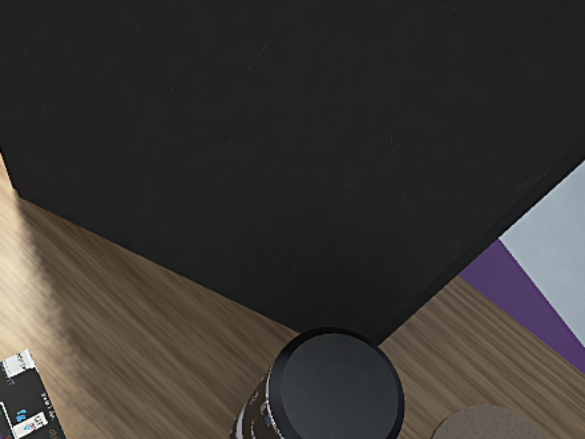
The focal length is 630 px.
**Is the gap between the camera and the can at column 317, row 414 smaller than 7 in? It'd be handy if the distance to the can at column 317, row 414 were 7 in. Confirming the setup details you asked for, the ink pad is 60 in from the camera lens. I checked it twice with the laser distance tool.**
Nope.

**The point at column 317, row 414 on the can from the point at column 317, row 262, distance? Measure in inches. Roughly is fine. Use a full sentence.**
Measured in 3D, the distance from the point at column 317, row 414 on the can to the point at column 317, row 262 is 4 in.

